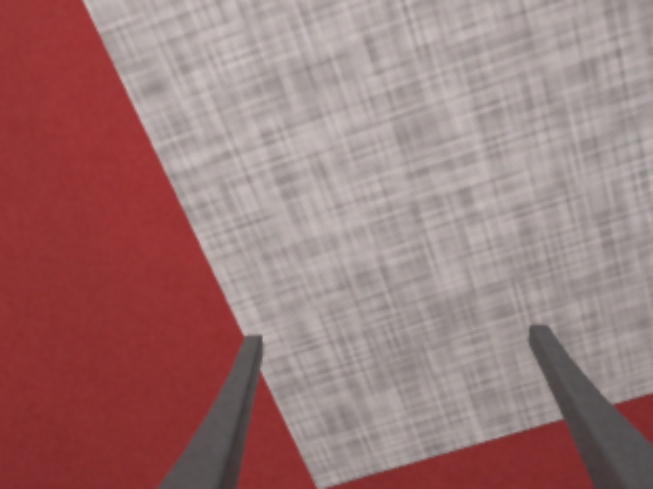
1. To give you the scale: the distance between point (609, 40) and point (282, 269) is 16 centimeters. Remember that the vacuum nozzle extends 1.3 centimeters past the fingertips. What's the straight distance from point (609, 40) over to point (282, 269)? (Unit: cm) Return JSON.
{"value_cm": 16}
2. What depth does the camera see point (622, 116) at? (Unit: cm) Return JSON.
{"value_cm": 21.7}
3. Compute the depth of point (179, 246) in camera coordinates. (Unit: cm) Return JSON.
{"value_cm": 24.6}
